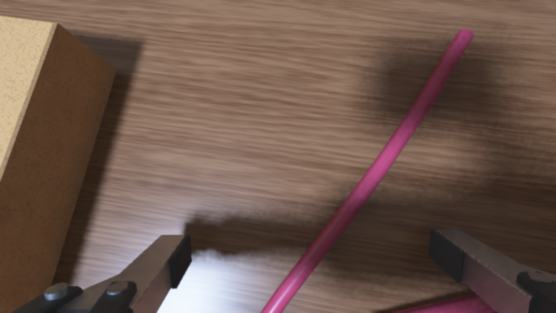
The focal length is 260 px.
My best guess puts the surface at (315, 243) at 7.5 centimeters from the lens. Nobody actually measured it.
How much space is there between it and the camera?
Roughly 10.3 centimeters

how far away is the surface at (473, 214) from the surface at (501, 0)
Roughly 10.3 centimeters

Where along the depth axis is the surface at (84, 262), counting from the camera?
Roughly 11.2 centimeters

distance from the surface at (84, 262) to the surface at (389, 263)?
Roughly 12.8 centimeters

